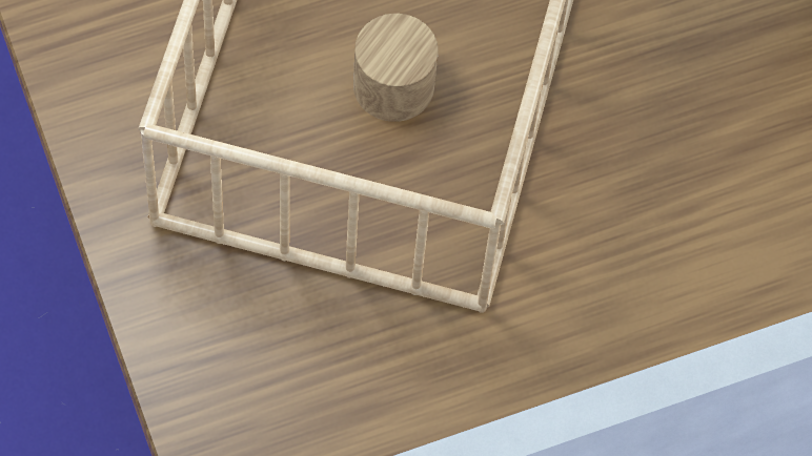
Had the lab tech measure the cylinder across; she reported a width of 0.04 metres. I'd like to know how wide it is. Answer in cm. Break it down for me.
Real size ≈ 4.0 cm (given)
No estimate is needed, so the answer is 4.0 cm.
